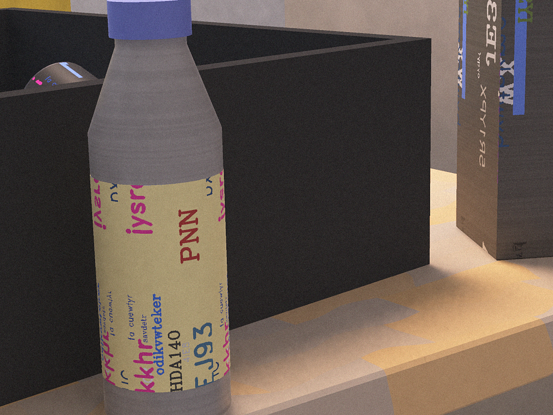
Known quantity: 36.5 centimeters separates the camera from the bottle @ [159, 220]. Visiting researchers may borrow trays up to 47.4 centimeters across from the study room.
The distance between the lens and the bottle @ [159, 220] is 36.5 centimeters.
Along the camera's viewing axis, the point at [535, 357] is 47.6 centimeters out.
